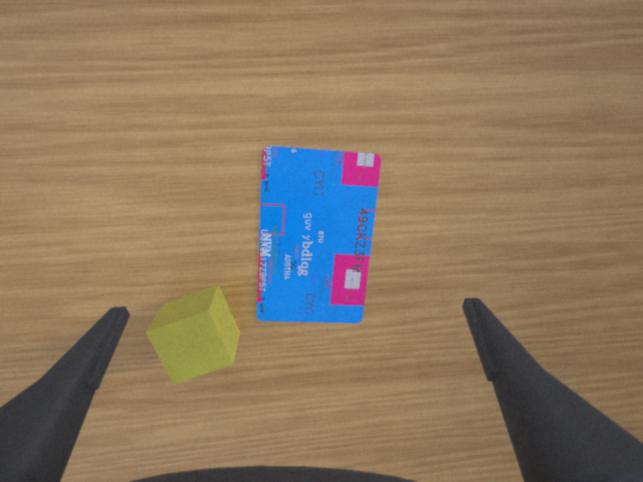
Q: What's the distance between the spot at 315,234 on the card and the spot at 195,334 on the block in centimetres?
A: 7cm
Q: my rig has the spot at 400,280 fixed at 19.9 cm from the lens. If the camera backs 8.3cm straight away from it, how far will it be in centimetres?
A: 28.2cm
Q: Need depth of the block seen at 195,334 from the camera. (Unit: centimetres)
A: 16.7cm
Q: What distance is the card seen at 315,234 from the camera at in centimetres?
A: 18.7cm
